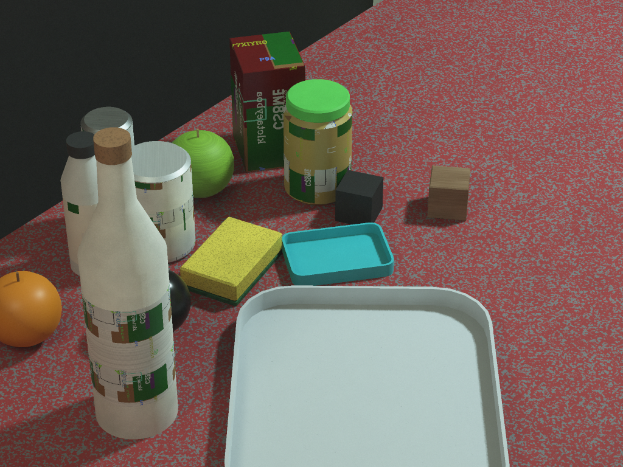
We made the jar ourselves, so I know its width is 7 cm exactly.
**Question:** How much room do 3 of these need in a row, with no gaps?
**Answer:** 21 cm

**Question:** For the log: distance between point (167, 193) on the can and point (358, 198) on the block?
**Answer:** about 21 cm

